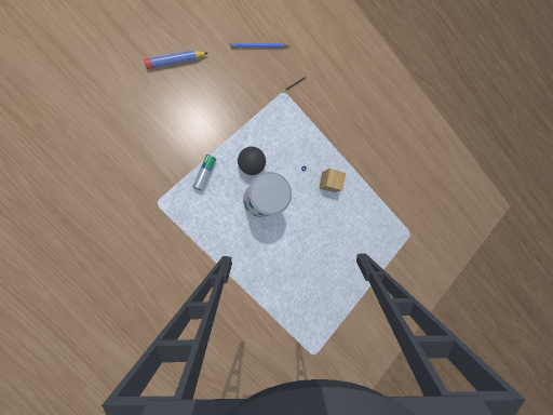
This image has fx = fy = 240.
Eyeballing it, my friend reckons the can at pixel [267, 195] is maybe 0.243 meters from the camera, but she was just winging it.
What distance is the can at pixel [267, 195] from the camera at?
0.408 meters
